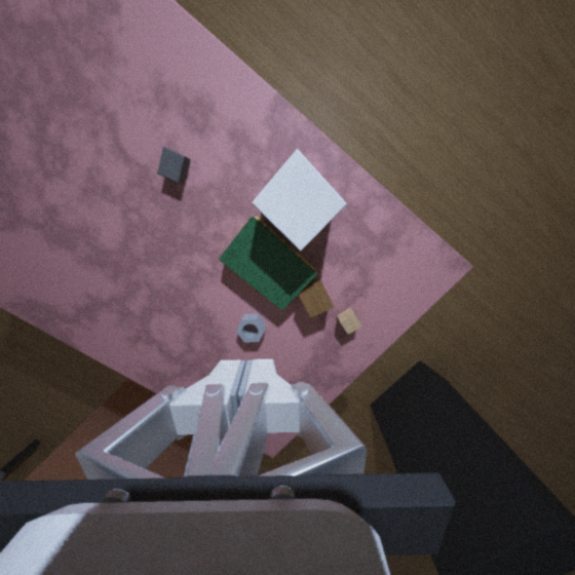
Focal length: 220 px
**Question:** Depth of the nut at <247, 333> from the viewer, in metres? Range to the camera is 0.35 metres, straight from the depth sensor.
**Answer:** 0.35 metres.

